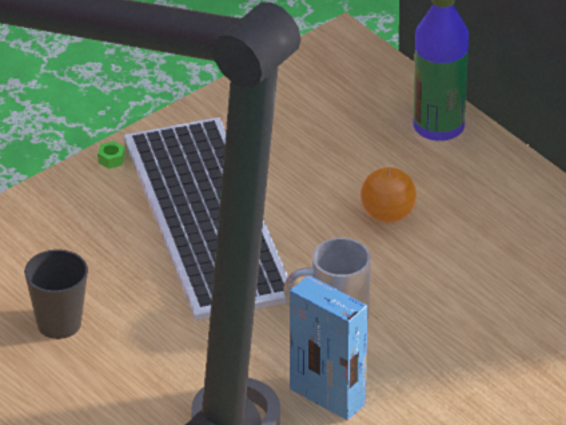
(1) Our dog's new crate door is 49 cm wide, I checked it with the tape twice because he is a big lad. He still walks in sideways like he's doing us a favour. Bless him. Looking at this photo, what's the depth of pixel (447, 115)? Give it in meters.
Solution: 4.8 m
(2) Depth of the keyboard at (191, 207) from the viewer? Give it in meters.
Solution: 4.71 m
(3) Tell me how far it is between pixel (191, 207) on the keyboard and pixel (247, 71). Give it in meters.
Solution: 0.95 m
